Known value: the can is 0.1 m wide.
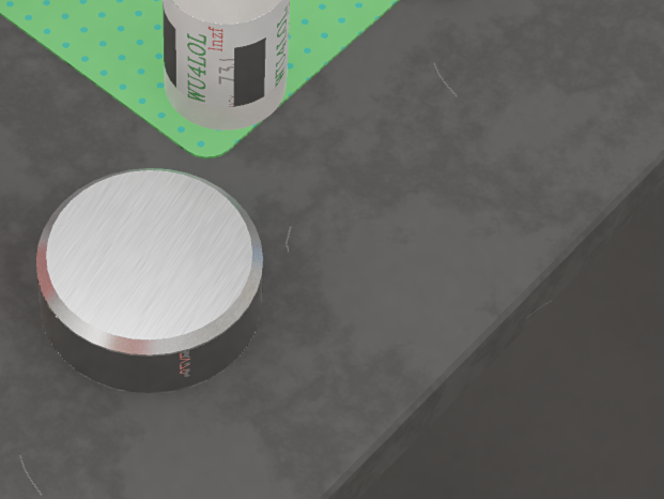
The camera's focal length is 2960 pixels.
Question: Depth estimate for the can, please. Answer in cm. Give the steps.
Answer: Real span ~ 10.0 cm, as given
Edges: (37, 281), (262, 281)
Apparent span = 262 - 37 = 225 px
Depth = focal length * real span / apparent span = 2960 * 10.0 / 225 = 131.6 cm
